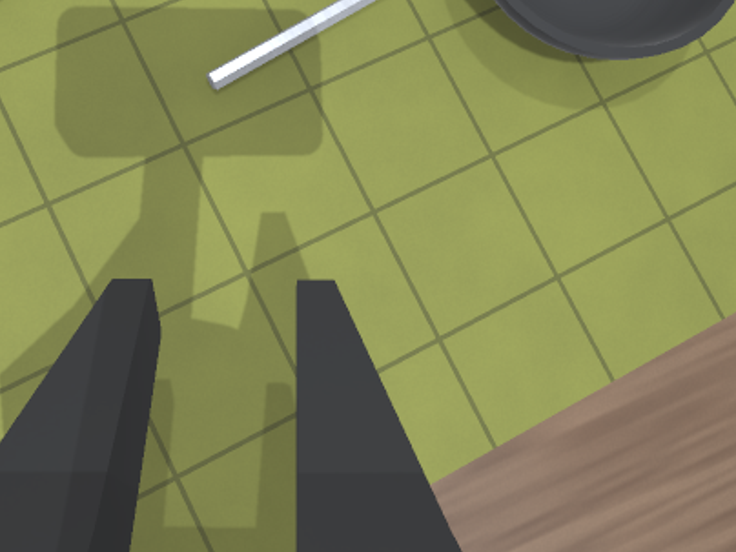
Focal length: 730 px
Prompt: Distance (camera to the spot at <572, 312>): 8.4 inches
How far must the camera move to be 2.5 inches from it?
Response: 5.9 inches

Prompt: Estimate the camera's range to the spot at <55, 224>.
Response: About 7.3 inches

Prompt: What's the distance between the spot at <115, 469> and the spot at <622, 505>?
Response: About 6.2 inches

